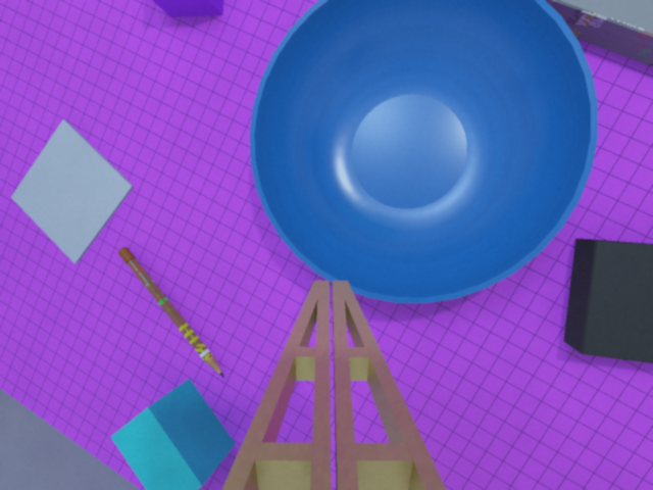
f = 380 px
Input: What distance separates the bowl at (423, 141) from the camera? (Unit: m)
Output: 0.23 m
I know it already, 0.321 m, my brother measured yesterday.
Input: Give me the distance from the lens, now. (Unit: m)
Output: 0.321 m
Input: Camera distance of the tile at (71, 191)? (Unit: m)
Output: 0.397 m
